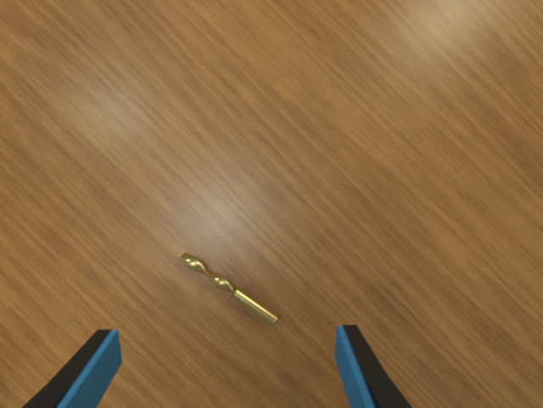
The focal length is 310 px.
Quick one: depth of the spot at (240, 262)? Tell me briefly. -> Looks like 0.186 m.
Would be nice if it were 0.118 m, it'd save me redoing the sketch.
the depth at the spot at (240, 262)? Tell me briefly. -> About 0.186 m.
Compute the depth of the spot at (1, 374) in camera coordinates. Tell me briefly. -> Roughly 0.18 m.
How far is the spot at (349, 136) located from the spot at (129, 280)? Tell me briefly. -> About 0.157 m.
